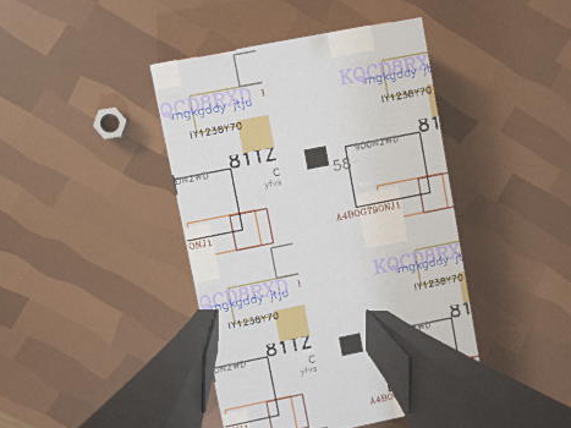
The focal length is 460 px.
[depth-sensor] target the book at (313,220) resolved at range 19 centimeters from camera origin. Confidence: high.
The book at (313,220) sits 19 centimeters from the camera.
